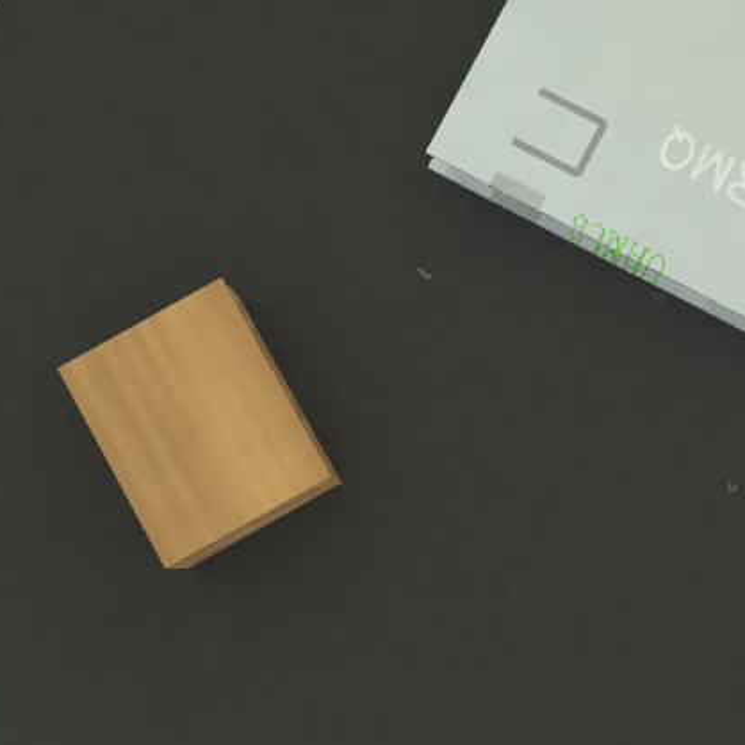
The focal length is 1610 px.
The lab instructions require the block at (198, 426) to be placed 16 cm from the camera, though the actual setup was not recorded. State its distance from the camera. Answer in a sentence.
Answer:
Relative to the camera, the block at (198, 426) sits at a depth of 26.7 cm.
